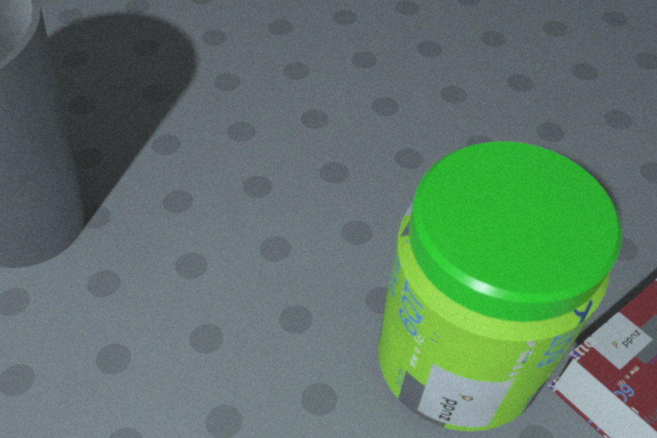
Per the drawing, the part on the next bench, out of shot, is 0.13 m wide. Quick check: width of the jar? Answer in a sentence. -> Width-wise, the jar comes in at 0.067 m.
